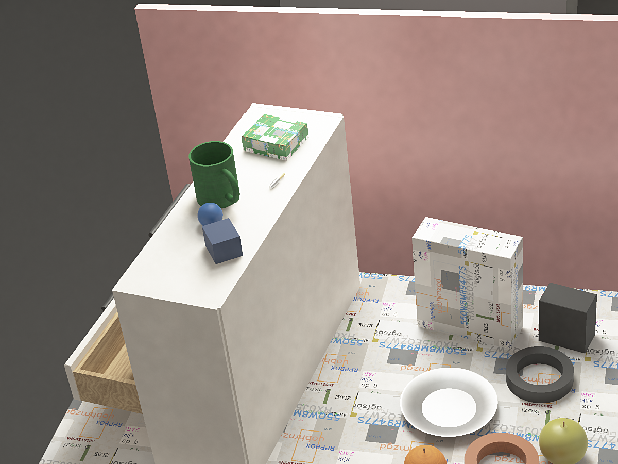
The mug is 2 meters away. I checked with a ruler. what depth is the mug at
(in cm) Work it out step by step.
Distance = 200.0 cm, as given
No estimate is needed, so the answer is 200.0 cm.
